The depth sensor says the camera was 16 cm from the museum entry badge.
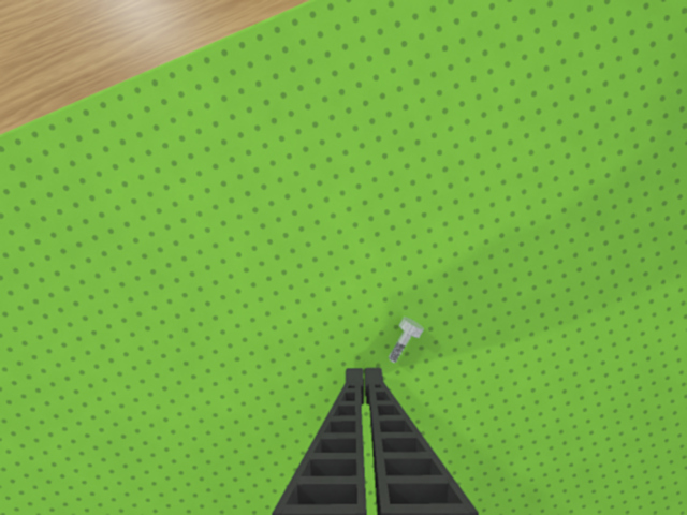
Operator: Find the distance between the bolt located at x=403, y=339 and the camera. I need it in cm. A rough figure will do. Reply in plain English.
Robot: Maybe 18 cm.
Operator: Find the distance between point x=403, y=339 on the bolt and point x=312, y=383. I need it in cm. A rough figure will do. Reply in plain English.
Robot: I get 6 cm.
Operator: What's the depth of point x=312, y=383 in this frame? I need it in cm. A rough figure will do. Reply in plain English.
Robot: I'd estimate 19 cm.
